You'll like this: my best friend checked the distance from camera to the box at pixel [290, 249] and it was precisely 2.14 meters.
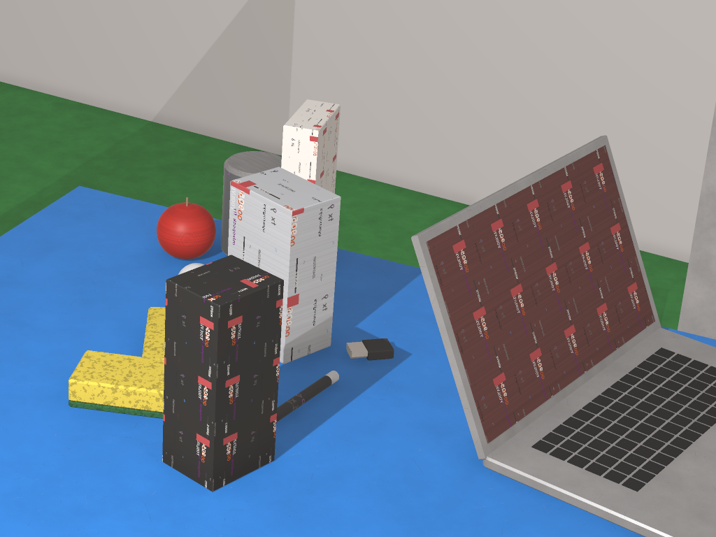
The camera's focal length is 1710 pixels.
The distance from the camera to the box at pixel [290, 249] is 2.14 meters.
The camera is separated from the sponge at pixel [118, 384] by 2.06 meters.
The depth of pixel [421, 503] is 1.94 meters.
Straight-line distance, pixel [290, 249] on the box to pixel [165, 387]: 0.29 meters.
